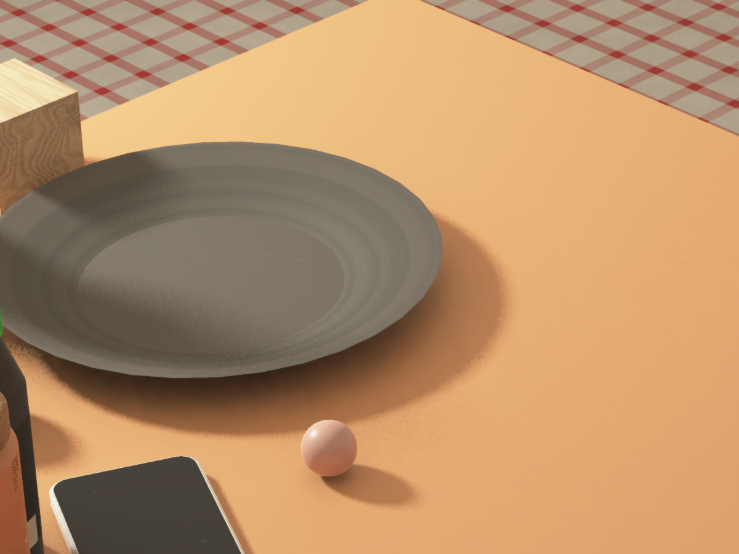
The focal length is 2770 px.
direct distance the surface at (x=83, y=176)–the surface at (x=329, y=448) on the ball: 0.3 m.
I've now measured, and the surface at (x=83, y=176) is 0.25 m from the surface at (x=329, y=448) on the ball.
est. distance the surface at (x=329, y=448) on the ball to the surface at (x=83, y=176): 0.25 m.
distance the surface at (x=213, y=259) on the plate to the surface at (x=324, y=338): 0.09 m.
